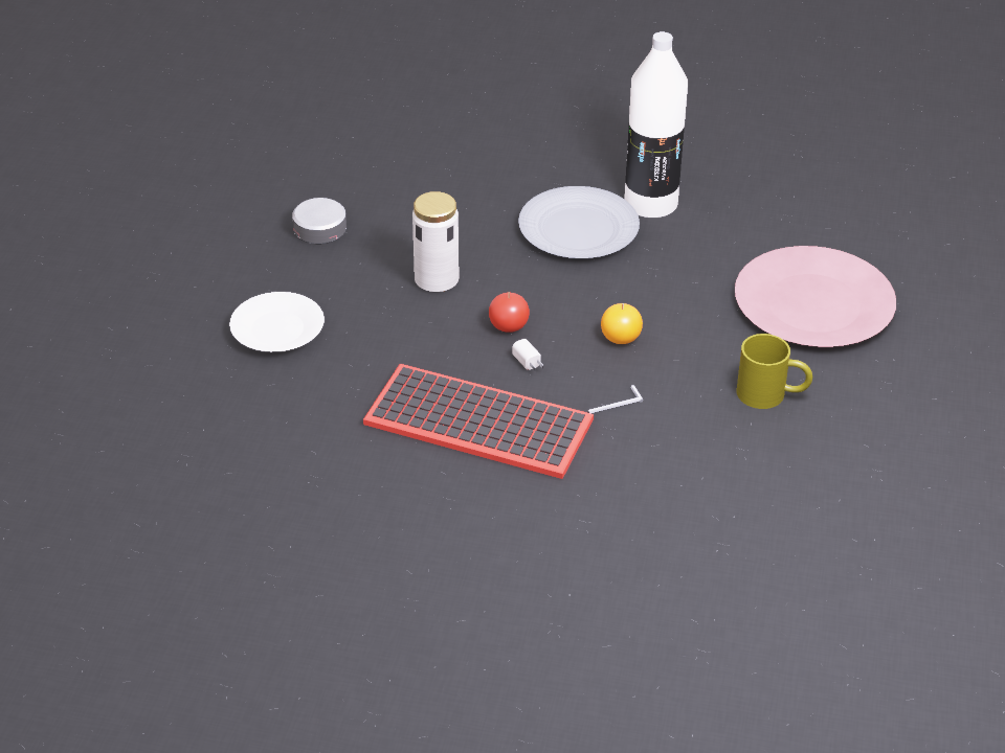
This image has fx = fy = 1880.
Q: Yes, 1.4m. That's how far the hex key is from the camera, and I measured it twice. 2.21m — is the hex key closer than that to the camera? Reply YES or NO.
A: YES.
